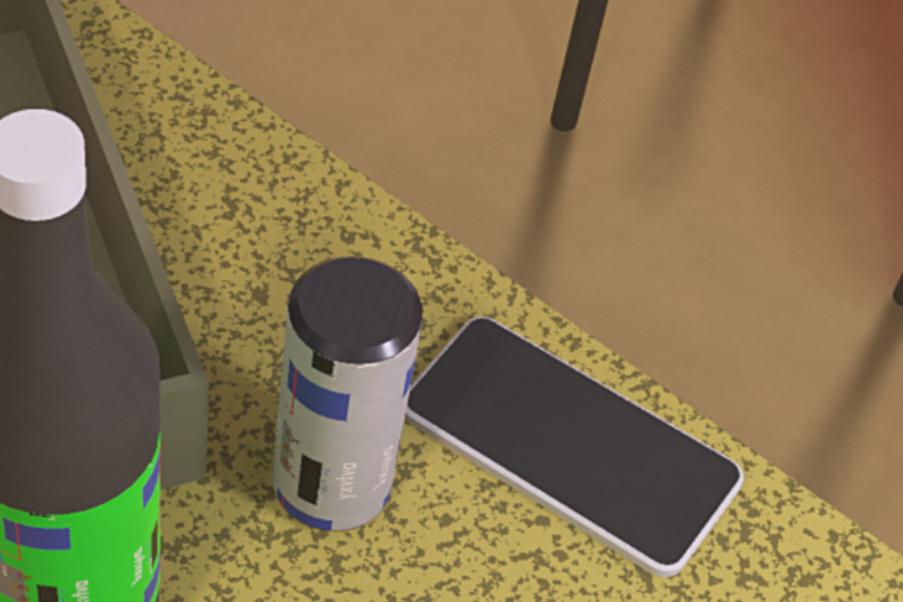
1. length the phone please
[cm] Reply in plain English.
That's around 14.4 cm.
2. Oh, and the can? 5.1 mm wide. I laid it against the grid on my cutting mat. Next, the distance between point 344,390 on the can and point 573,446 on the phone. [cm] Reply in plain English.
15.8 cm
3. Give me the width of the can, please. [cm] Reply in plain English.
I think there's been a mix-up: it looks like 5.1 cm, not 5.1 mm.
